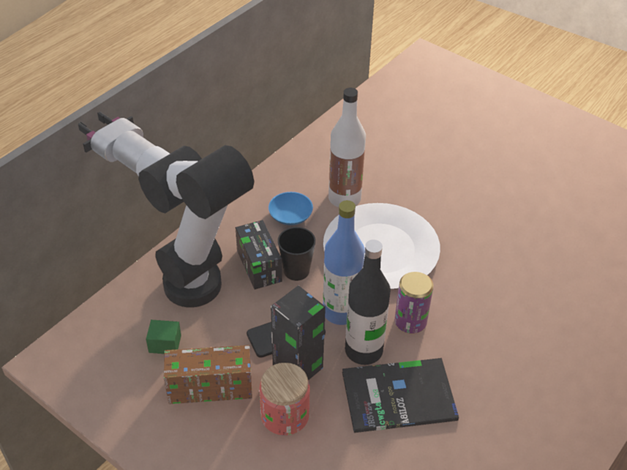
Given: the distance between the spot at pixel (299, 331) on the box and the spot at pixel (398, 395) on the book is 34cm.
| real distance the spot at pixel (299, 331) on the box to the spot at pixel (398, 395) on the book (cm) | 34 |
